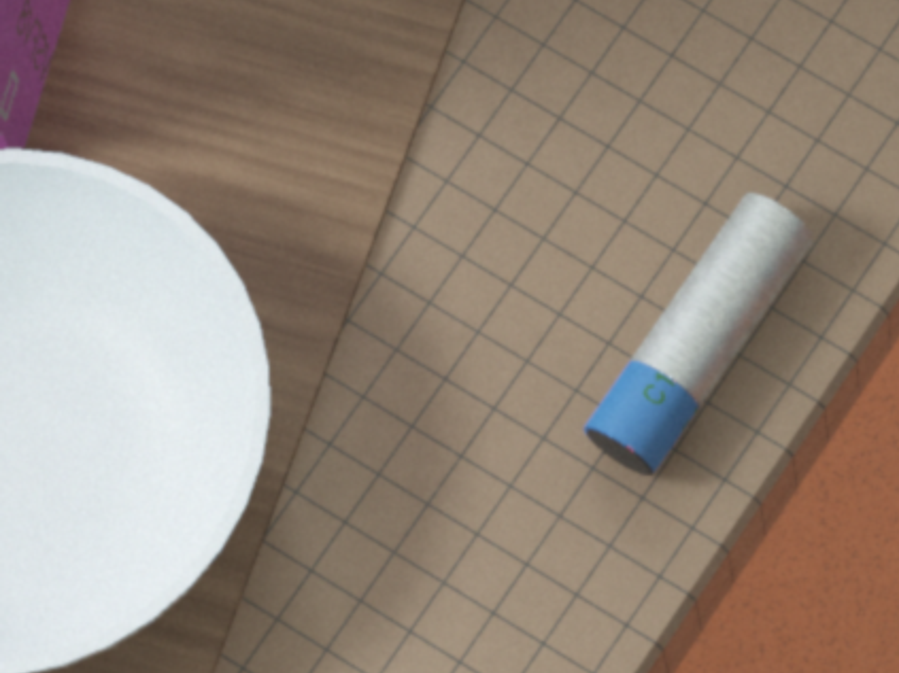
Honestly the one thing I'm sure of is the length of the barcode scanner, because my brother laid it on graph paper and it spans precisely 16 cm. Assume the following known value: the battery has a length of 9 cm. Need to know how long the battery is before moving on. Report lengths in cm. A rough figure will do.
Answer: 9
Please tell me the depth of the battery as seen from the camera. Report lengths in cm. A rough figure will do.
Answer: 142
